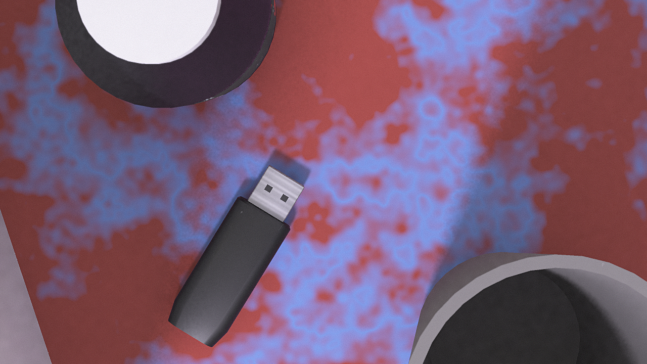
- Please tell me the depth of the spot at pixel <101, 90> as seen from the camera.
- 50.7 cm.
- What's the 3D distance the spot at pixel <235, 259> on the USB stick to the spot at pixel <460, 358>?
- 7.1 cm.
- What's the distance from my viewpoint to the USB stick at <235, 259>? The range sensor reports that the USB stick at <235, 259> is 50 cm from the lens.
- 50 cm.
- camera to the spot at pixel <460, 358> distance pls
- 50.8 cm.
